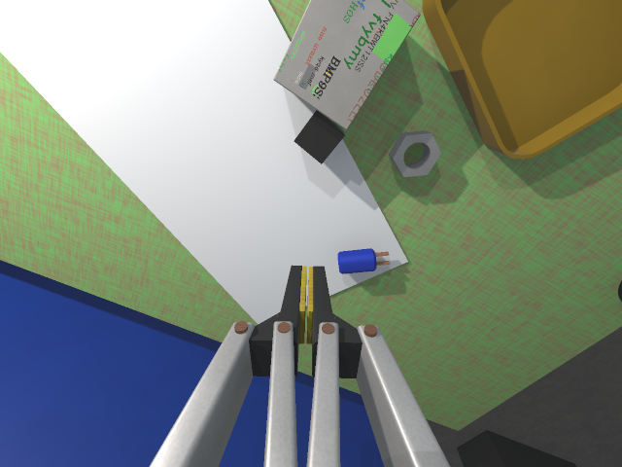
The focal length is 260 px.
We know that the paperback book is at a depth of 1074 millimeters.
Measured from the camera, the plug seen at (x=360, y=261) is 297 millimeters away.
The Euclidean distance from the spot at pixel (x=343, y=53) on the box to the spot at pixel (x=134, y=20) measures 186 millimeters.
